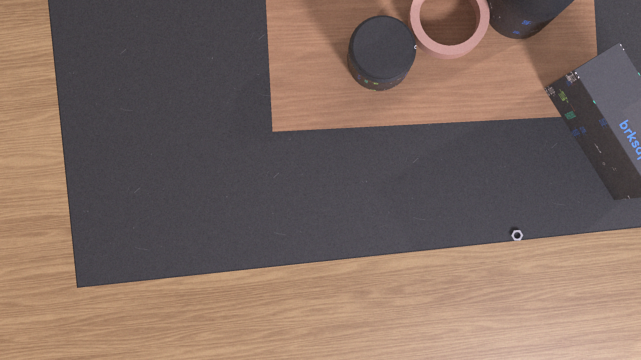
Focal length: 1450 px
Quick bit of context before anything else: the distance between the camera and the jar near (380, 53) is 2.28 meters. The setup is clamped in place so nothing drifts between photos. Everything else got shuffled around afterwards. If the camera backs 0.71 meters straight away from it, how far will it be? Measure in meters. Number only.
2.99
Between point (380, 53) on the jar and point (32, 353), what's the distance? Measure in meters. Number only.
1.68
